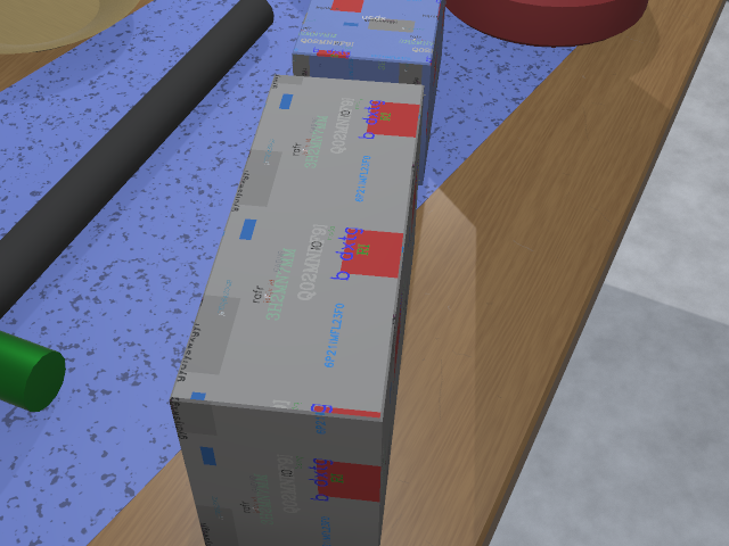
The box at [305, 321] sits 0.3m from the camera.
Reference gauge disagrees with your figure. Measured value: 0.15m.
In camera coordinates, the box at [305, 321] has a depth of 0.15m.
